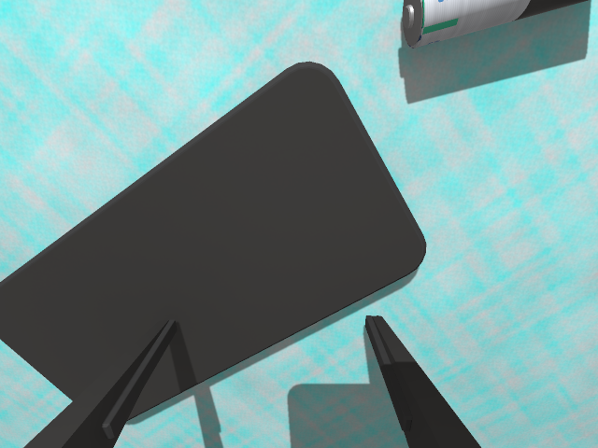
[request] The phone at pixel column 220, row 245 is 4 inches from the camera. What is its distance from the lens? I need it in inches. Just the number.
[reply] 4
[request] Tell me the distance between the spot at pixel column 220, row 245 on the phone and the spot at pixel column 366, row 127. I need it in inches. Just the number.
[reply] 3
